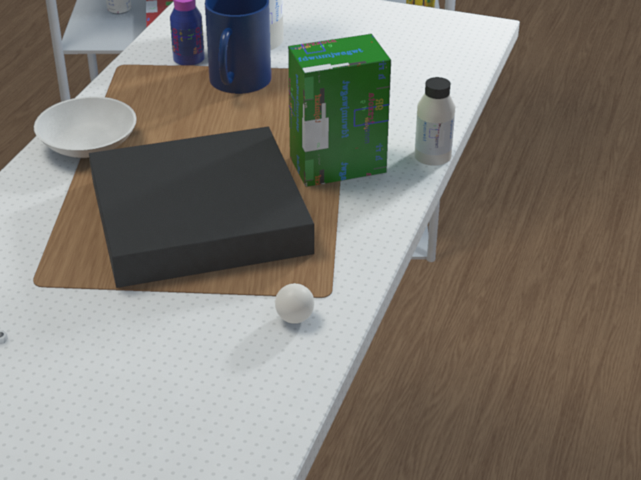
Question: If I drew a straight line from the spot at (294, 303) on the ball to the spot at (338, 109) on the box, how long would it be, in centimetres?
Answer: 27 cm.

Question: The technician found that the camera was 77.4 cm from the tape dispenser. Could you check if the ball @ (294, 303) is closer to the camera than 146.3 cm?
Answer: Yes.

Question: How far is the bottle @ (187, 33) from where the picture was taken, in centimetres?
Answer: 157.8 cm.

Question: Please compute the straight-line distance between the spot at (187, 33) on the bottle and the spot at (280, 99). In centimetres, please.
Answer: 16.5 cm.

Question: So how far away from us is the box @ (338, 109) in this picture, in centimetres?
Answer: 132.4 cm.

